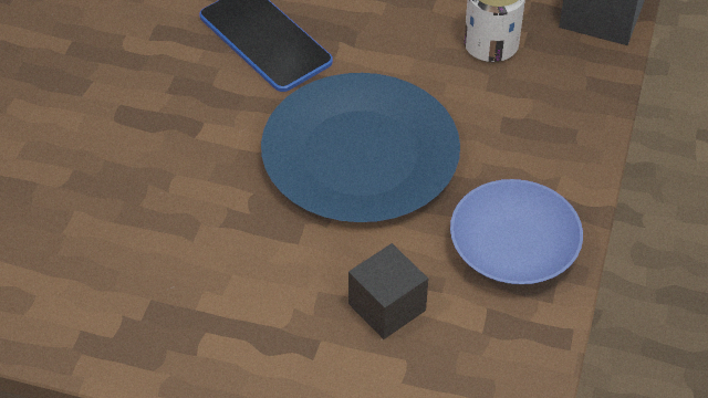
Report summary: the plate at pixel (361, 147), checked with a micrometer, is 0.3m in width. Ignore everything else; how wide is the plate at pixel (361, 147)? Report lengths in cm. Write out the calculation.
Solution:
Actual span = 30.0 cm (as stated)
No estimate is needed, so the answer is 30.0 cm.
